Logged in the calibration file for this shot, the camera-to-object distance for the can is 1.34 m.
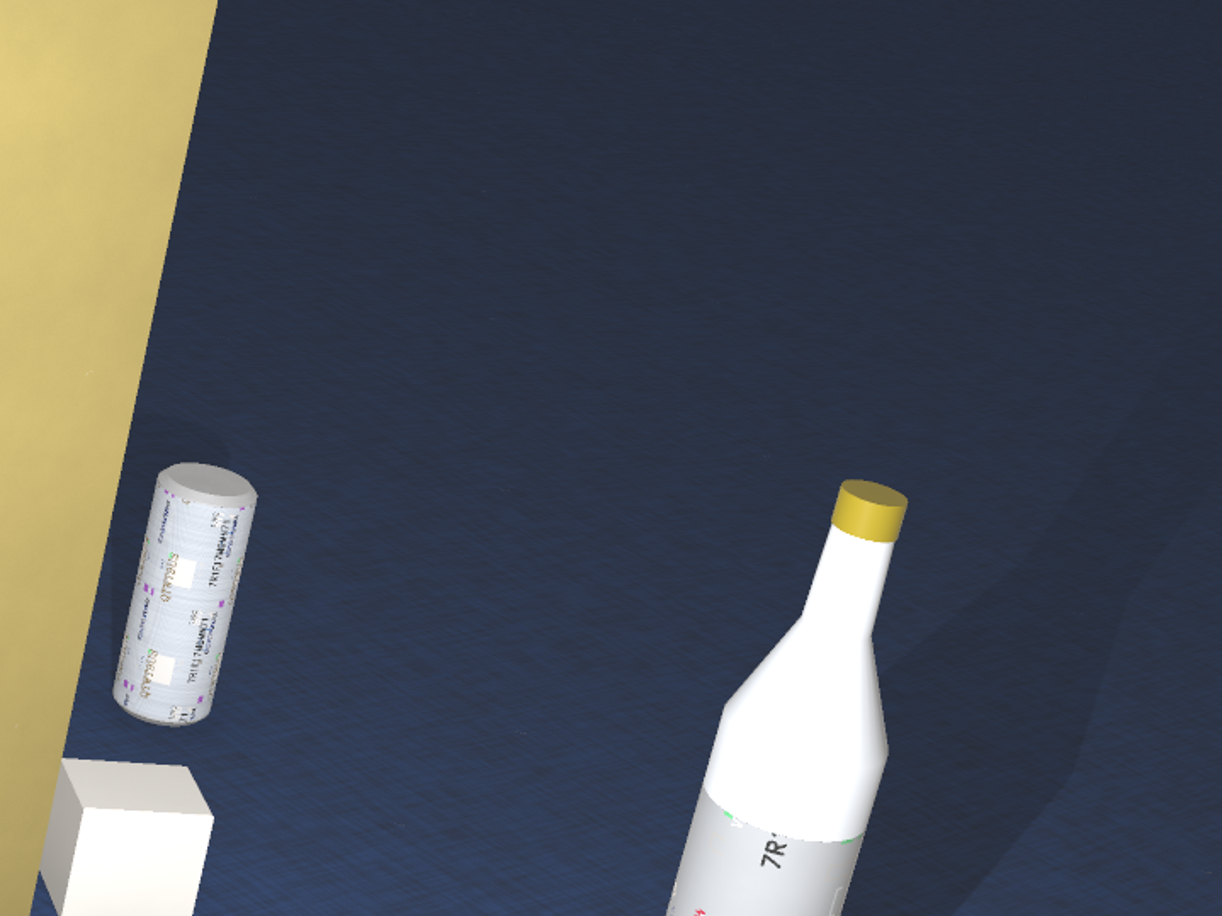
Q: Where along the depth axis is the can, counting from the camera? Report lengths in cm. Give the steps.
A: Distance = 134.0 cm (as stated)
No estimate is needed, so the answer is 134.0 cm.
